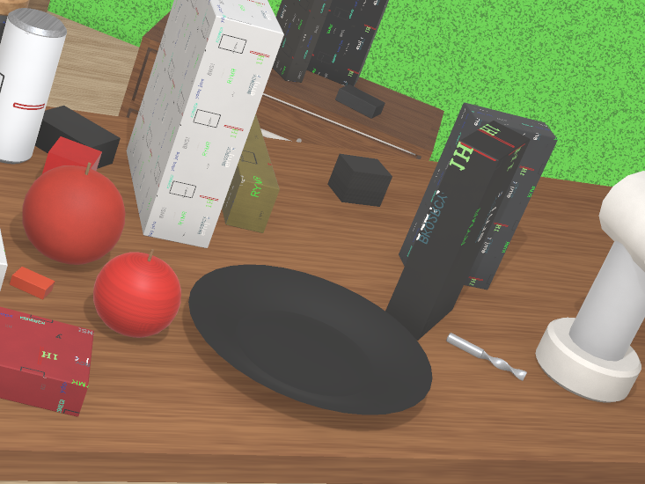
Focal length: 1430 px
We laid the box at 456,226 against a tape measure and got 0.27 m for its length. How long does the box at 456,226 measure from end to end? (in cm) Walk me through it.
Actual size ≈ 27.0 cm (as stated)
No estimate is needed, so the answer is 27.0 cm.
